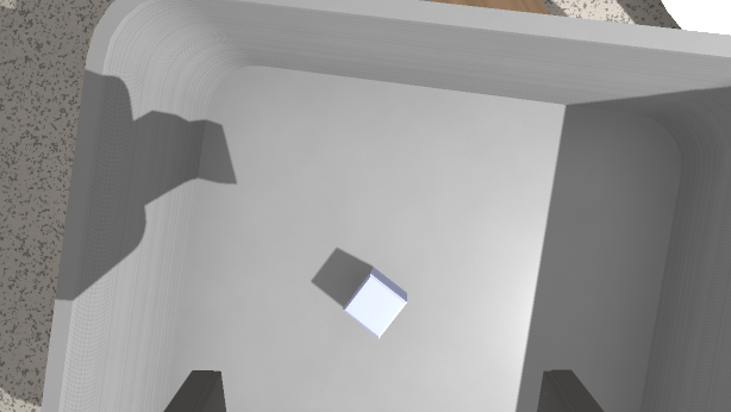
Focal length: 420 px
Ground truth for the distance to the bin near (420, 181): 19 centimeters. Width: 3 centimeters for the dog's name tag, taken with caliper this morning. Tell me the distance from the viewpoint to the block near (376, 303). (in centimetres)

17.3 cm

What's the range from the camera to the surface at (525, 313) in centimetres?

18.6 cm

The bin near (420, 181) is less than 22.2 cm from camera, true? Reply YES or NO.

YES

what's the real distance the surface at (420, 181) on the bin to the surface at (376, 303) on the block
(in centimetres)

5.7 cm

